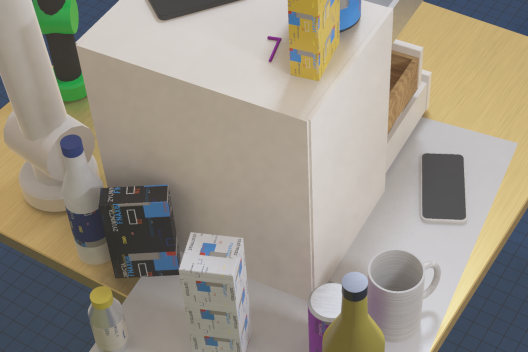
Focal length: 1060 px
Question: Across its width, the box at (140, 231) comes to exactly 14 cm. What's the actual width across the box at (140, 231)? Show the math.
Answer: True size ≈ 14.0 cm (your figure)
Answer: 14.0 cm
